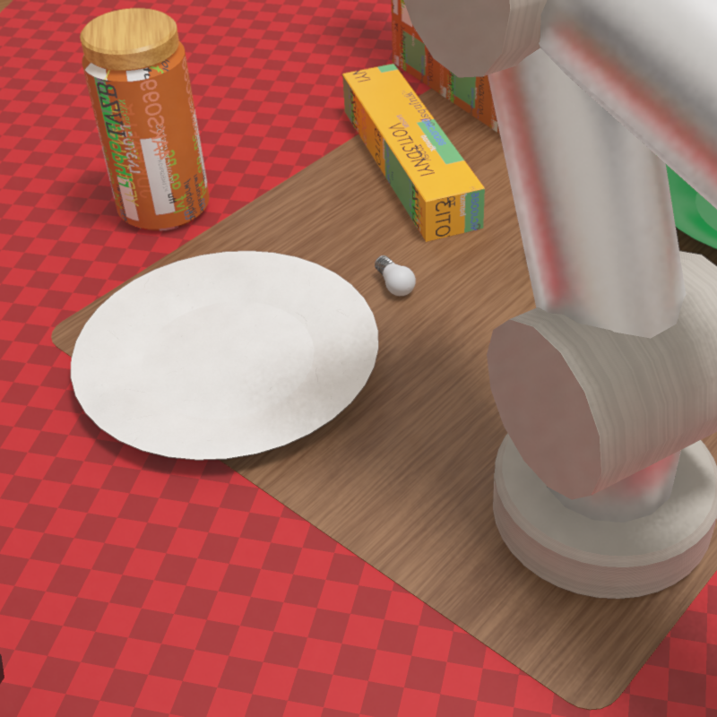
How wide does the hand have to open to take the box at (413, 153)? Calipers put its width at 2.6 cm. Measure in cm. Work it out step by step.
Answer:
Physical span ≈ 2.6 cm (as stated)
No estimate is needed, so the answer is 2.6 cm.
